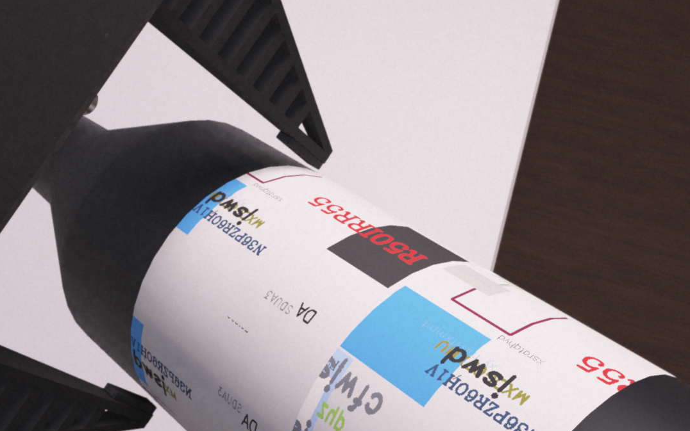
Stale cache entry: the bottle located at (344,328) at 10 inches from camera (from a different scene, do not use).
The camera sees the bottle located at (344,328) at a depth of 8 inches.
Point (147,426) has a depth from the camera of 21 inches.
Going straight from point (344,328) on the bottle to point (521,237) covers 49 inches.
